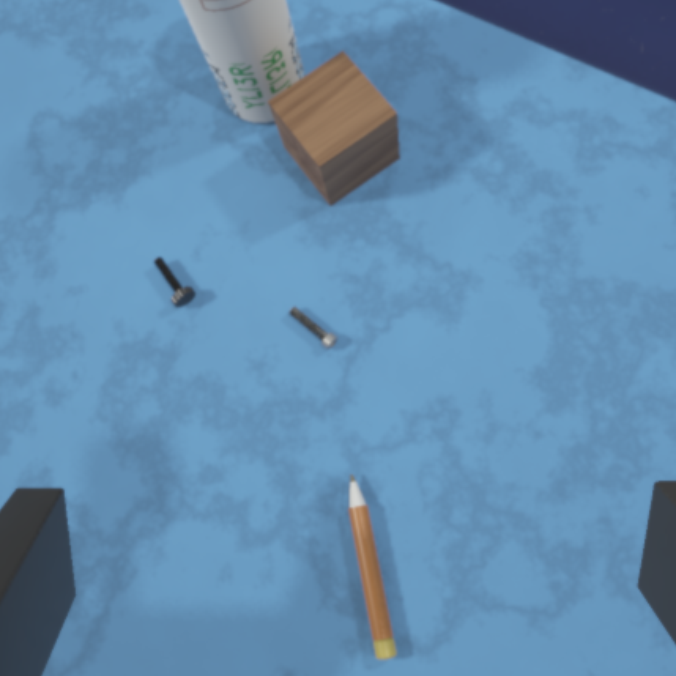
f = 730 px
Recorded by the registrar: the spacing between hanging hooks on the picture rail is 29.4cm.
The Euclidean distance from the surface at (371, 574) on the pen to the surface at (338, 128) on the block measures 23.3cm.
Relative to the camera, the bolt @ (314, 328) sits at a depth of 41.3cm.
